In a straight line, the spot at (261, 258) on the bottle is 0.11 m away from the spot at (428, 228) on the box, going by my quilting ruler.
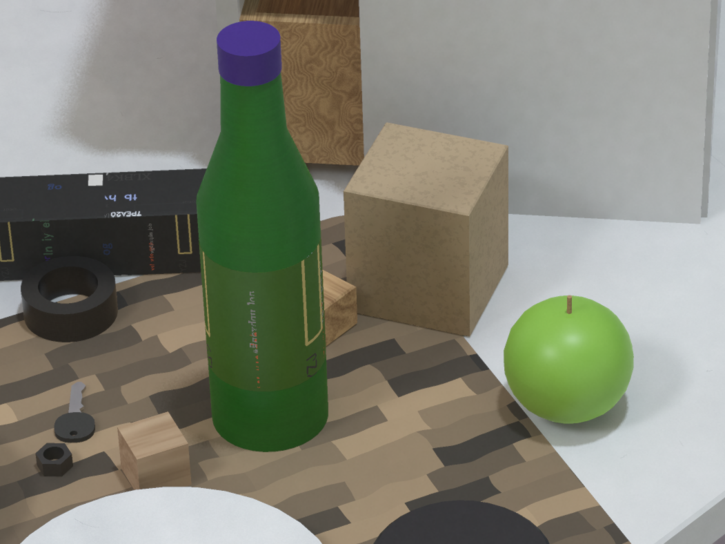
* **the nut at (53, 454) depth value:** 1.29 m.
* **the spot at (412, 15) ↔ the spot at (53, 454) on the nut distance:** 0.24 m.
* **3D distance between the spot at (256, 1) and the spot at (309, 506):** 0.25 m.
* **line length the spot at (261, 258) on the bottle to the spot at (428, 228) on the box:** 0.11 m.
